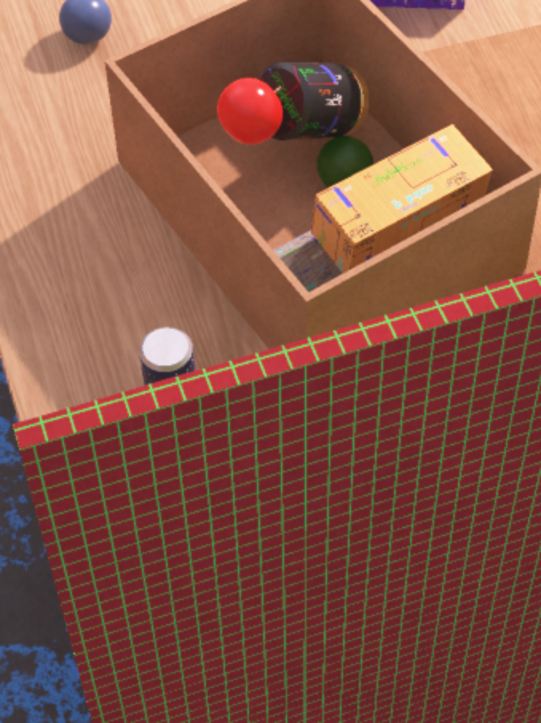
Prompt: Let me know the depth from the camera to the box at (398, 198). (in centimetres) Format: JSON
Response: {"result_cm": 163.7}

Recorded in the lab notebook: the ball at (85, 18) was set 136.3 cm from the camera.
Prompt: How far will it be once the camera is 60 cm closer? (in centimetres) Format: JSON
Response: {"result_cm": 76.3}

